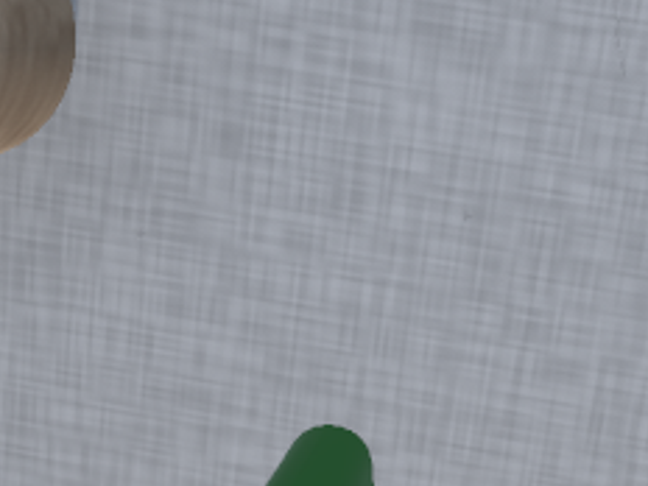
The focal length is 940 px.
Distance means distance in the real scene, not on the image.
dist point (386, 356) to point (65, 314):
0.058 metres
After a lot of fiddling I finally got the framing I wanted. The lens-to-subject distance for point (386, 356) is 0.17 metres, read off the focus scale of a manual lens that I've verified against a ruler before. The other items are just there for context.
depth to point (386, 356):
0.17 metres
